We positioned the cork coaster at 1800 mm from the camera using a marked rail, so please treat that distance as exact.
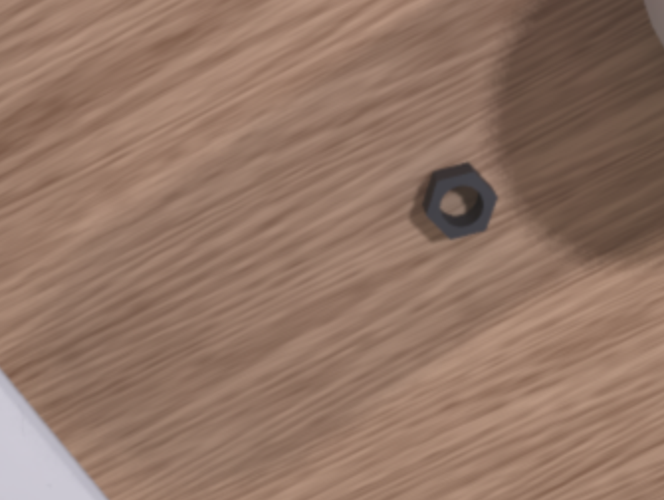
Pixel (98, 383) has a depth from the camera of 265 mm.
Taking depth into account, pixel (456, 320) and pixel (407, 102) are 62 mm apart.
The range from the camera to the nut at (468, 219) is 246 mm.
